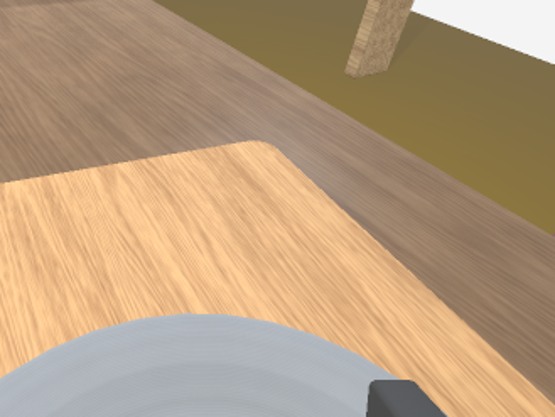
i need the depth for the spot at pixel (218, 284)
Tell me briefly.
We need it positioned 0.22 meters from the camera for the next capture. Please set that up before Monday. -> The camera is 0.258 meters from the spot at pixel (218, 284).
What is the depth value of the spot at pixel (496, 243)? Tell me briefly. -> It's about 0.354 meters away.
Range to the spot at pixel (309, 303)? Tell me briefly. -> Estimated at 0.263 meters.
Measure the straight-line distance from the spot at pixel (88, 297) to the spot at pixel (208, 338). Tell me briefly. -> ~0.076 meters
